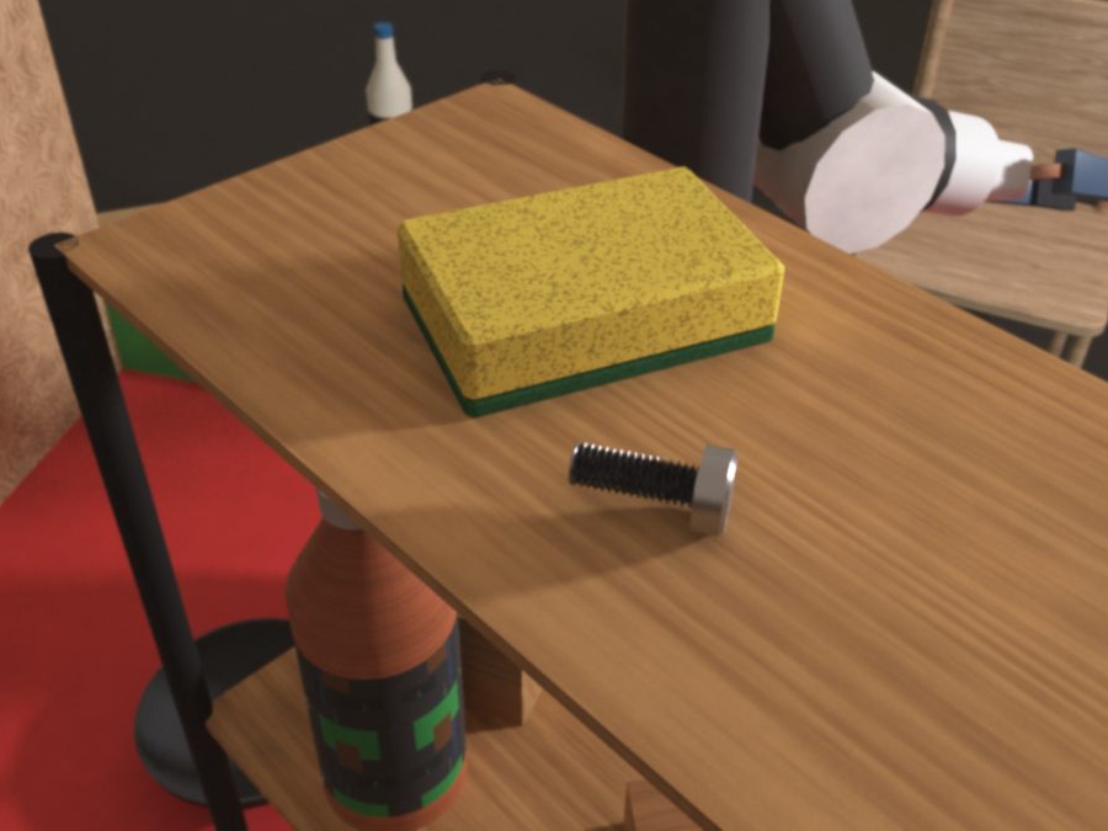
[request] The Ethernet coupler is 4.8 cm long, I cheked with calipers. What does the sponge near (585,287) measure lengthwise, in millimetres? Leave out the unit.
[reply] 106
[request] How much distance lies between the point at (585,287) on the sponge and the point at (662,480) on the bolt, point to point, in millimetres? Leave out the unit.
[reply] 68
